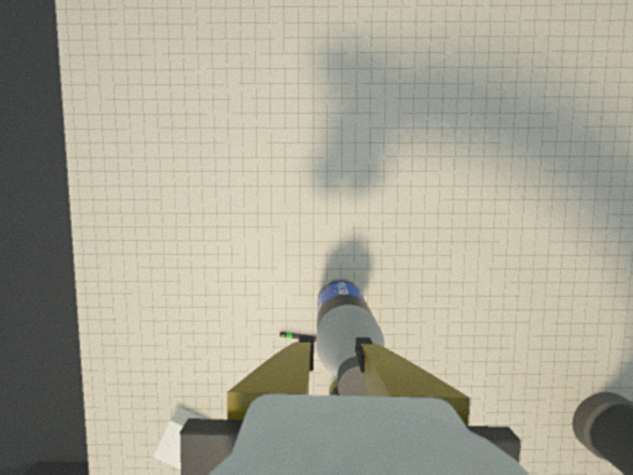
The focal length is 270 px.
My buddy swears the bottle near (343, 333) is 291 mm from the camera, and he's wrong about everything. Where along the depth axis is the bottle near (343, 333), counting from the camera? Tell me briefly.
Depth: 218 mm.
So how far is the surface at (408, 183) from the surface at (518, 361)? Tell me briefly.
roughly 296 mm
